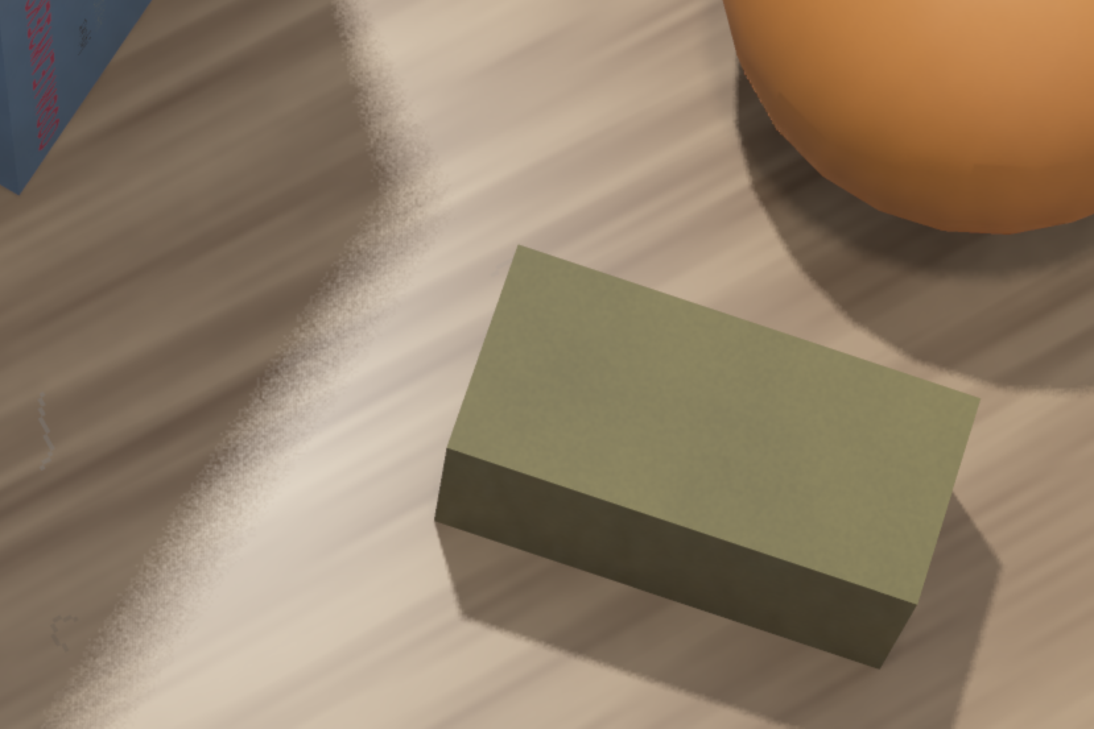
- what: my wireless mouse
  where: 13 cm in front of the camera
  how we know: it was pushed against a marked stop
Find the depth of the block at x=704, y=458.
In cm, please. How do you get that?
Real span ≈ 6.3 cm
Opposite edges: (470, 380), (937, 536)
Apparent span = √((937 - 470)² + (536 - 380)²) = 492 px
Focal length ≈ 4520 px
Depth = focal length × real span / apparent span = 4520 × 6.3 / 492 = 57.9 cm
